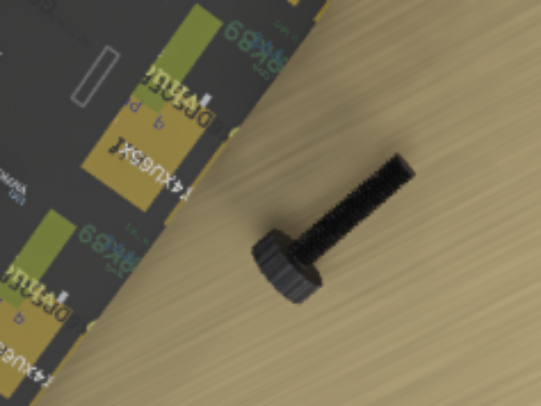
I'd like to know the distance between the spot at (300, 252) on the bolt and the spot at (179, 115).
The direct distance between the spot at (300, 252) on the bolt and the spot at (179, 115) works out to 4.6 centimeters.
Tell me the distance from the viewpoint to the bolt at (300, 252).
The distance between the lens and the bolt at (300, 252) is 26.2 centimeters.
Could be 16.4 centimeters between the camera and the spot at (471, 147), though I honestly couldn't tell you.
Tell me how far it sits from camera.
Measured from the camera, the spot at (471, 147) is 26.3 centimeters away.
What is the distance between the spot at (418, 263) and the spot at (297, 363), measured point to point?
Measured in 3D, the distance from the spot at (418, 263) to the spot at (297, 363) is 4.3 centimeters.
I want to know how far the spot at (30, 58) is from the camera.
Along the camera's viewing axis, the spot at (30, 58) is 24.8 centimeters out.
